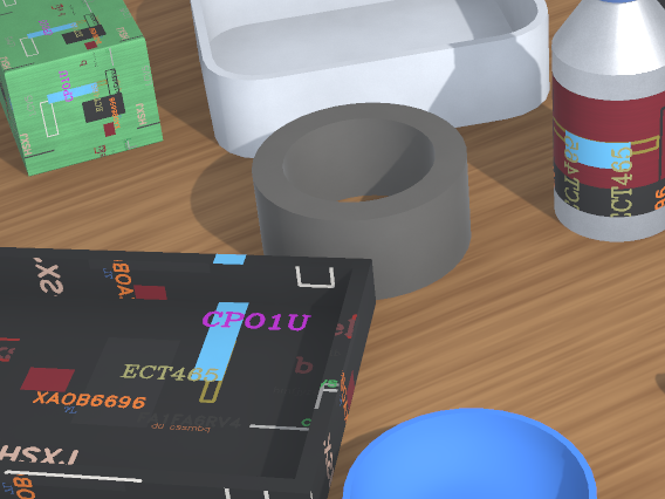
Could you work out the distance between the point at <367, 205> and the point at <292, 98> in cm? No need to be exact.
approx 13 centimetres
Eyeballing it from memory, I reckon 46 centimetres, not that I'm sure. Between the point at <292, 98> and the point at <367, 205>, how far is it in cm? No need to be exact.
Around 13 centimetres.
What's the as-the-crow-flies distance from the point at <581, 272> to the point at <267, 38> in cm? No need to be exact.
It comes to 31 centimetres.
